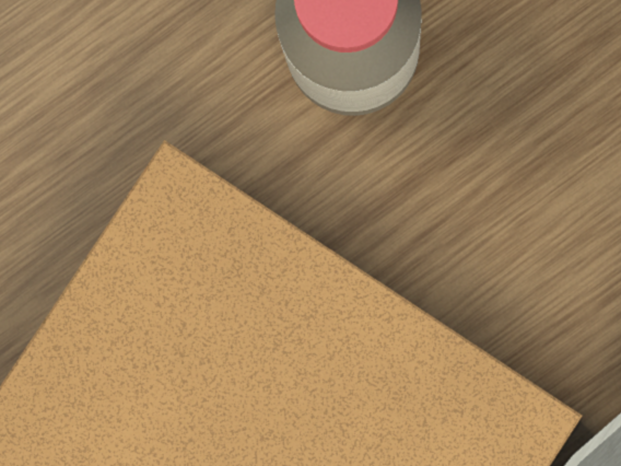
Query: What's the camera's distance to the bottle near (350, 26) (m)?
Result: 0.827 m
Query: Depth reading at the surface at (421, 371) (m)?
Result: 0.912 m
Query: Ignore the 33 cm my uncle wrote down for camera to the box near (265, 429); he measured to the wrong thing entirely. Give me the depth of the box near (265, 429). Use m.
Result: 0.913 m
